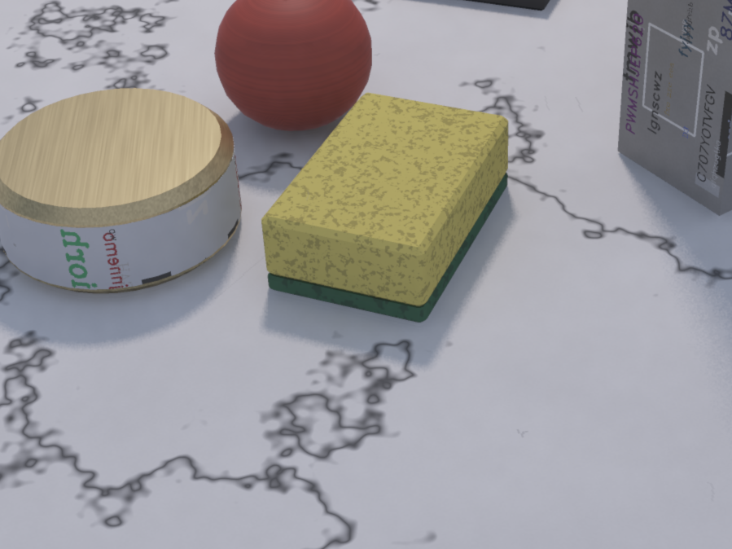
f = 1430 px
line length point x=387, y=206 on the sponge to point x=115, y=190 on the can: 4 inches
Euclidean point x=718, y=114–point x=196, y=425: 8 inches
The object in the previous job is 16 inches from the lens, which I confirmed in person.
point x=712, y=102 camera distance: 19 inches
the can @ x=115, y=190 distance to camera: 19 inches
